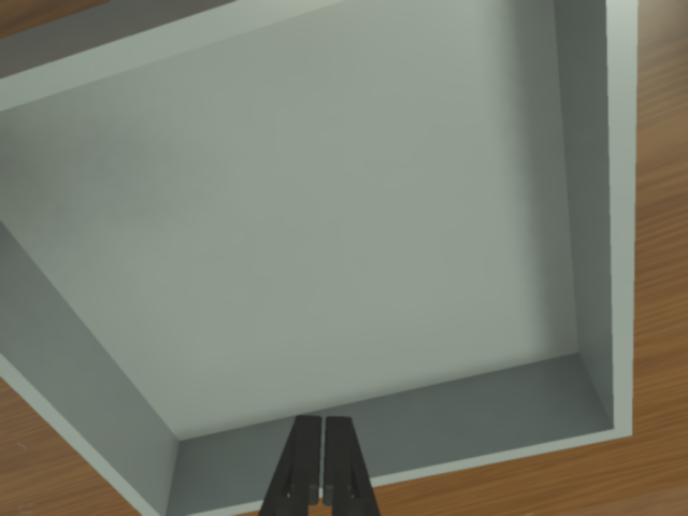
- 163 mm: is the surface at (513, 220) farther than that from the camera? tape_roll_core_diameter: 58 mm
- Yep
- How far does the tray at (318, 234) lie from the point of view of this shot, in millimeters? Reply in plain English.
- The tray at (318, 234) sits 230 mm from the camera.
